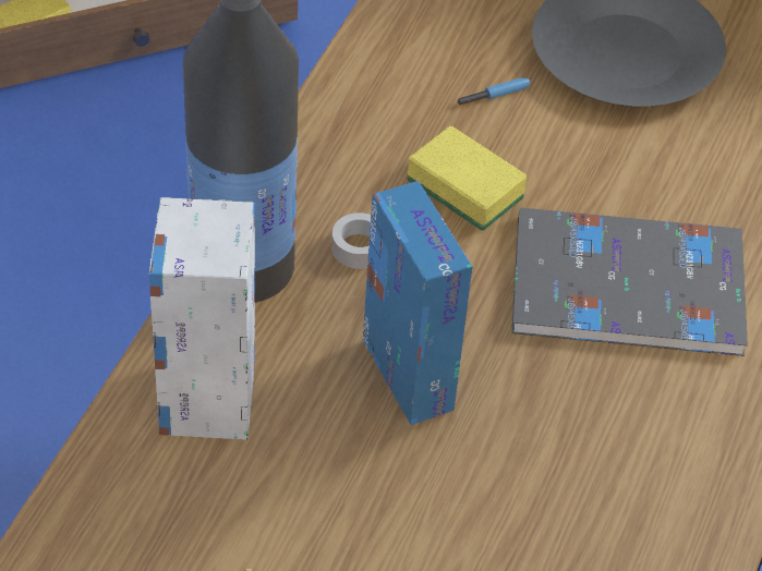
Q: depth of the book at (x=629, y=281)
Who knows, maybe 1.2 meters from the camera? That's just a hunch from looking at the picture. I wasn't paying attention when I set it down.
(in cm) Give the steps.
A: Real span ≈ 19.2 cm
Endpoints: (515, 270), (745, 292)
Span in pixels = √((745 - 515)² + (292 - 270)²) = 231 px
Focal length ≈ 1930 px
Depth = focal length × real span / span in pixels = 1930 × 19.2 / 231 = 160.4 cm
